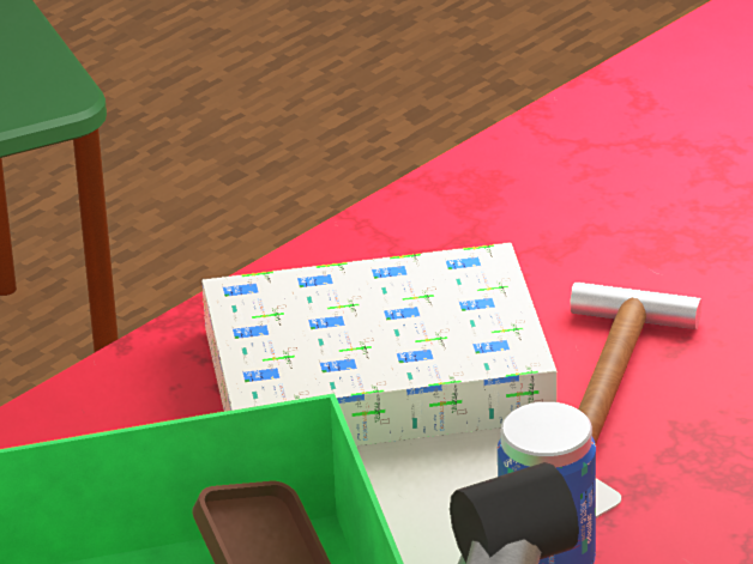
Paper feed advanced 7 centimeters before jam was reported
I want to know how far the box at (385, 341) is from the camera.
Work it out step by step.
Real size ≈ 27.4 cm
Opposite edges: (215, 370), (541, 331)
Size in pixels = √((541 - 215)² + (370 - 331)²) = 328 px
Focal length ≈ 3660 px
Depth = focal length × real size / size in pixels = 3660 × 27.4 / 328 = 305.7 cm
